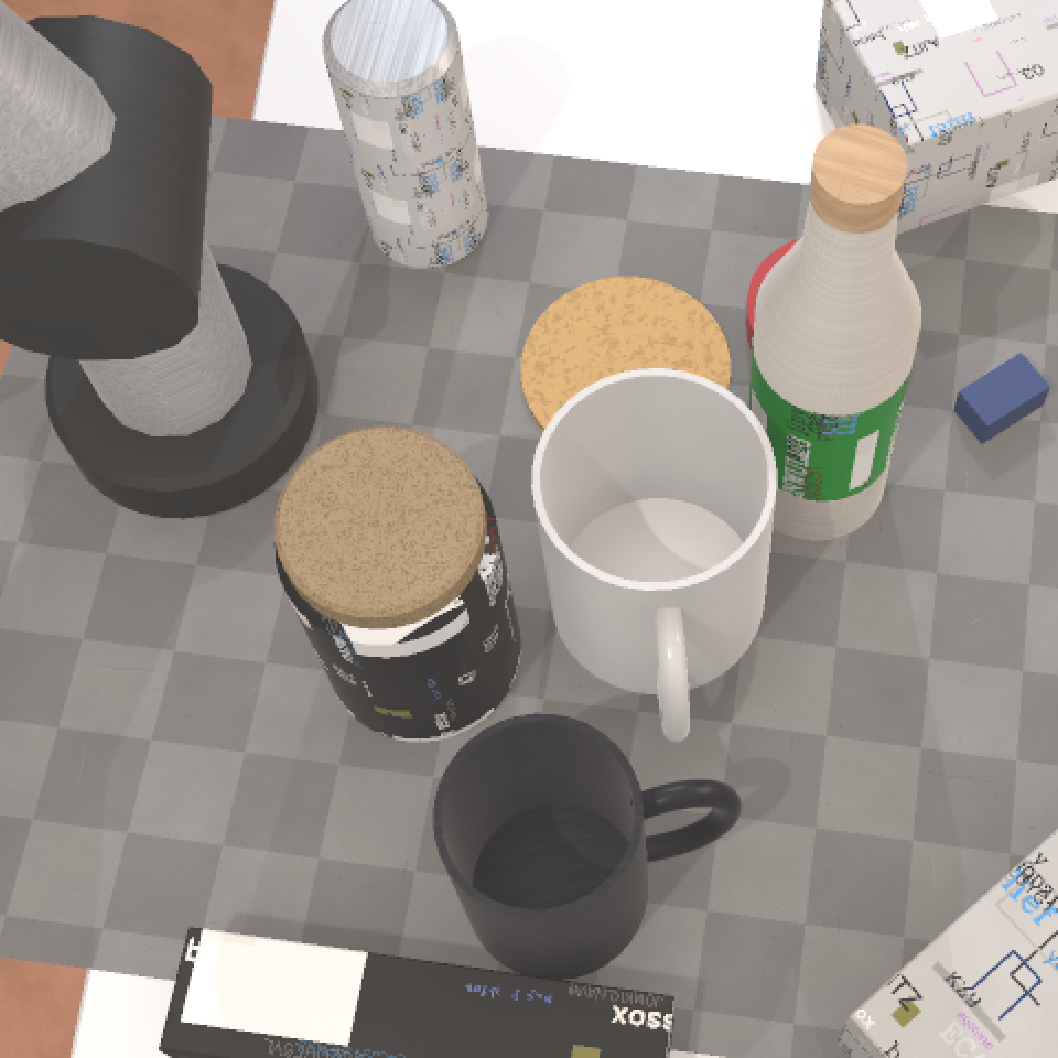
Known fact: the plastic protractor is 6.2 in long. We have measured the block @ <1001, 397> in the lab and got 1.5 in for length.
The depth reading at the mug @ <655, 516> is 32.6 in.
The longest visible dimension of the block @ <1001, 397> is 1.5 in.
